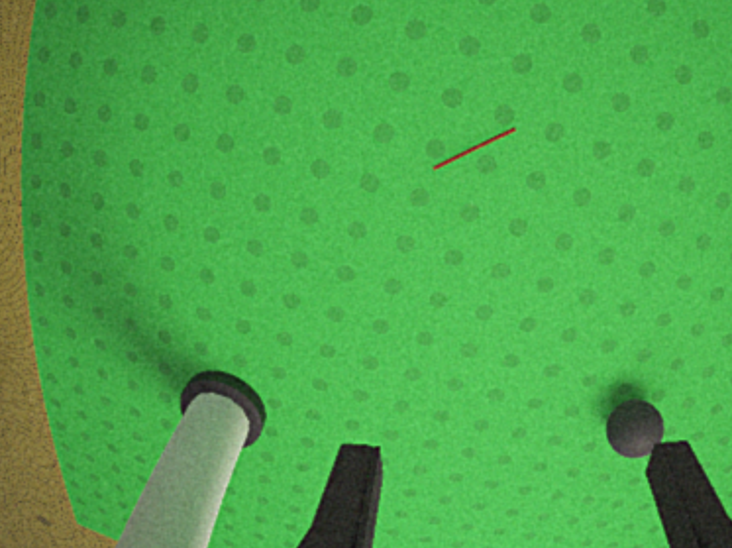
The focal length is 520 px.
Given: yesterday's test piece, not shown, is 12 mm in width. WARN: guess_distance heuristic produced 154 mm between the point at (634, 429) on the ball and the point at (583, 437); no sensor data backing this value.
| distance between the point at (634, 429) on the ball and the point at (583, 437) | 77 mm |
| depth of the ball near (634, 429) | 405 mm |
